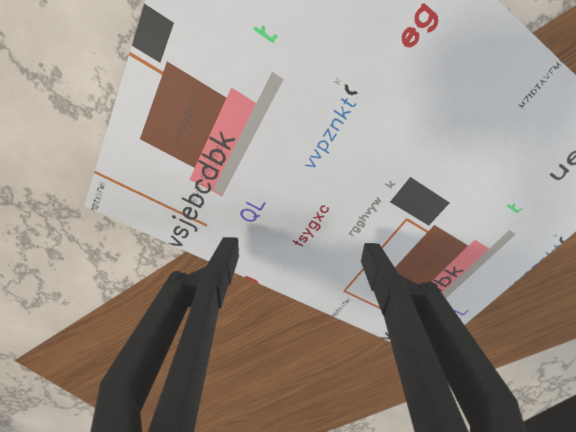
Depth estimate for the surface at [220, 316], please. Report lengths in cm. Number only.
21.4
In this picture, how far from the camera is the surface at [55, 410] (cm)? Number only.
26.6
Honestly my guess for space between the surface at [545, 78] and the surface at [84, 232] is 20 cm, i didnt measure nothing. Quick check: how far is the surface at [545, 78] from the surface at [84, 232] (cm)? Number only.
29.3
